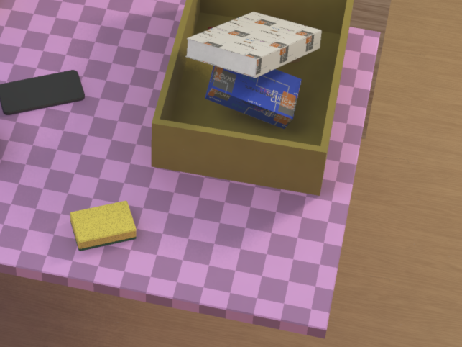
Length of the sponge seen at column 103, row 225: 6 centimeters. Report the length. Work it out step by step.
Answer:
Actual span = 6.0 cm (your figure)
Answer: 6.0 cm
